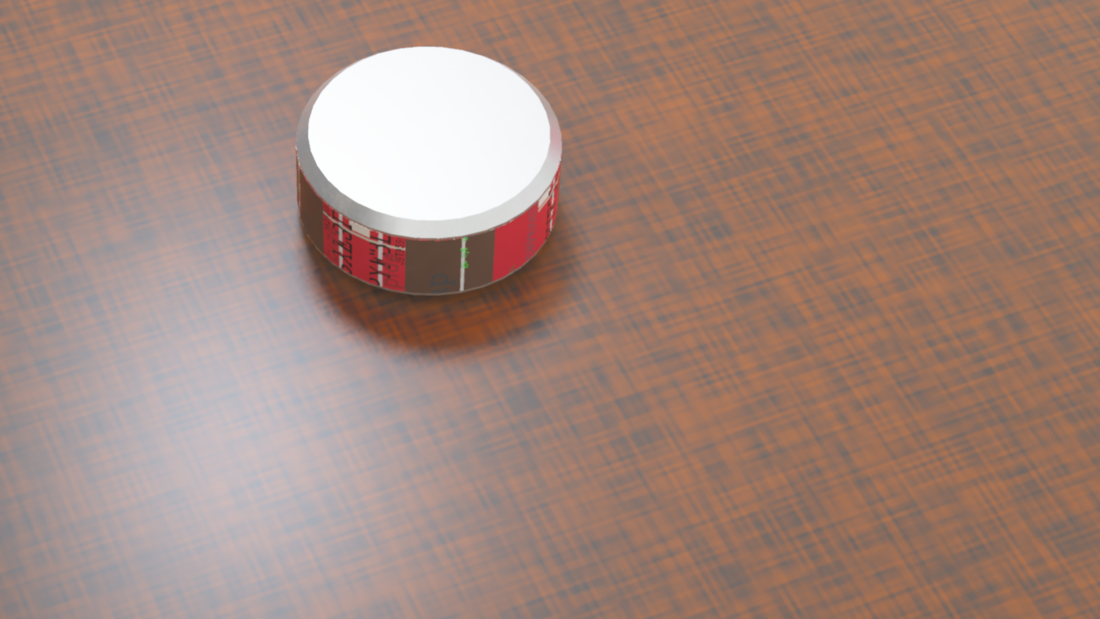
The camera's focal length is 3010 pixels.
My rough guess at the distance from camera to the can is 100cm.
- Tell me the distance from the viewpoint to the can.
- 94.7cm.
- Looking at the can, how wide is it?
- 8.4cm.
